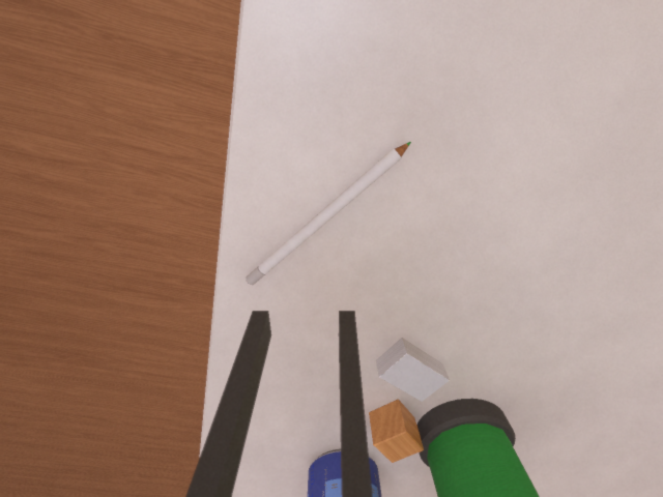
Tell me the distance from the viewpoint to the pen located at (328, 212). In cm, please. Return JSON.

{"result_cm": 19.6}

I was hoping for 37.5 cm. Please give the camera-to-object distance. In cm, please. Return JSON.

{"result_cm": 19.6}

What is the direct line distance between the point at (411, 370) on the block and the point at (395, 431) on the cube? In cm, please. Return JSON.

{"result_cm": 6.2}

